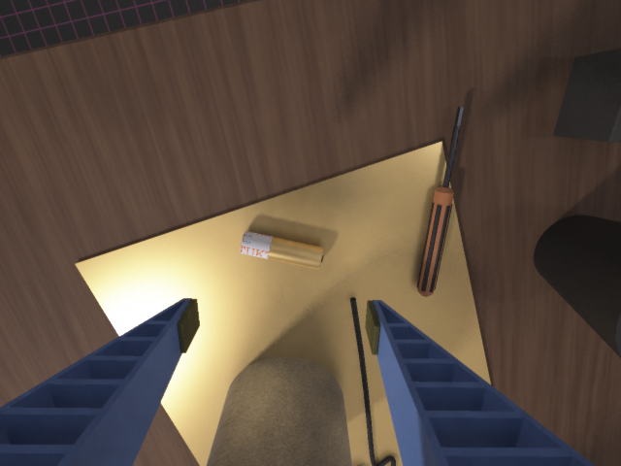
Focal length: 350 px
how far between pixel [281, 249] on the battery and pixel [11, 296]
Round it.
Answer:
0.19 meters.
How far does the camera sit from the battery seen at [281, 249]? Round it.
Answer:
0.21 meters.
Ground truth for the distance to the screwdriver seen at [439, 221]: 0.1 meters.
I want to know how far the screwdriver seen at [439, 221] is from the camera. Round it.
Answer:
0.1 meters.
